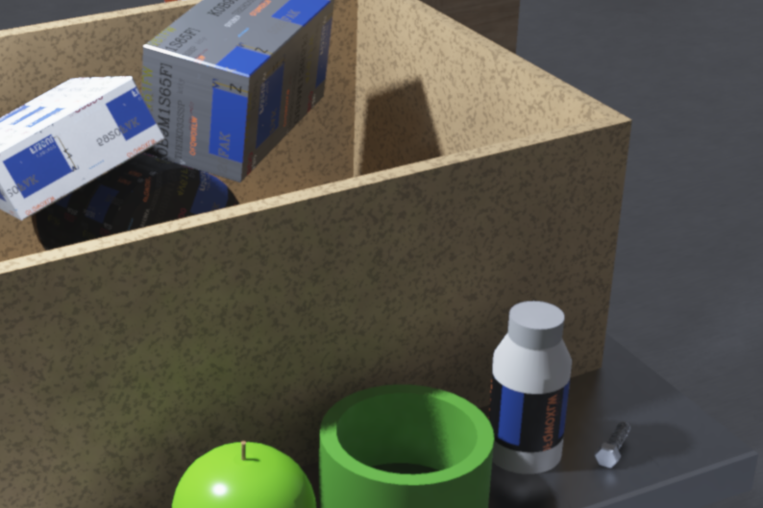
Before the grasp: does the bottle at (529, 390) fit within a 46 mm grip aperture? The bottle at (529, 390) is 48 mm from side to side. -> no
